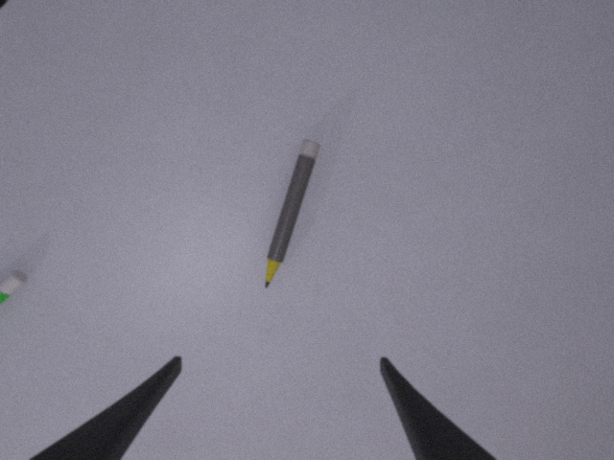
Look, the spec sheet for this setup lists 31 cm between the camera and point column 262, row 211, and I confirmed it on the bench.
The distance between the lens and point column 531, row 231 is 32 cm.
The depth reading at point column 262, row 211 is 31 cm.
